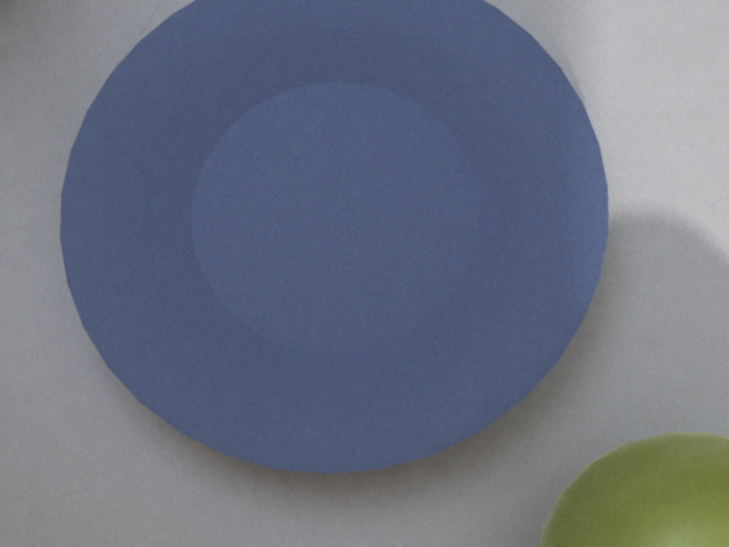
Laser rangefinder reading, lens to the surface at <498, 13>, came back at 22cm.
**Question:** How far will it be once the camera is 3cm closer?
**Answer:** 19cm

